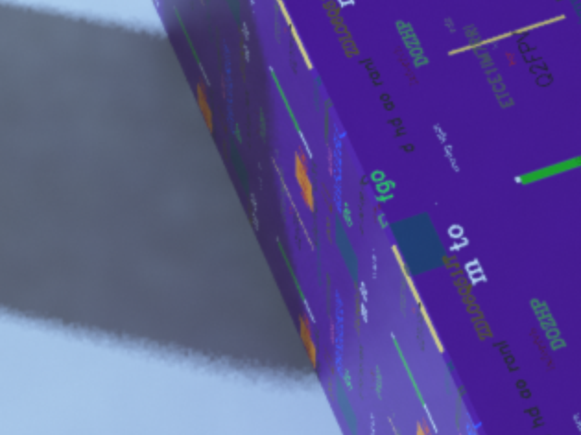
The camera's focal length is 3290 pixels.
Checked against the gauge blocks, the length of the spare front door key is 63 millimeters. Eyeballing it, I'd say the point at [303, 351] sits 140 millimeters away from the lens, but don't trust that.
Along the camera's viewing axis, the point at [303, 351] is 573 millimeters out.
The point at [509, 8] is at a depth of 495 millimeters.
